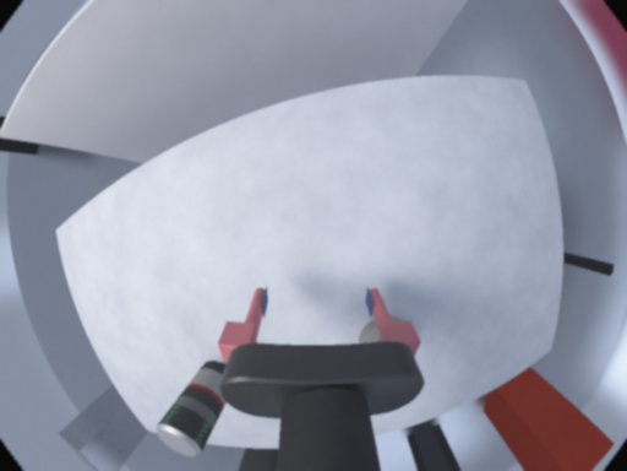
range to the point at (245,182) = 23.8 cm
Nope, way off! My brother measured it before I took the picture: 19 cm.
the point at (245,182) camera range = 19 cm
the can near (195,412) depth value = 13.3 cm
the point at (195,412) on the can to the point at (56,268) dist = 201.6 cm
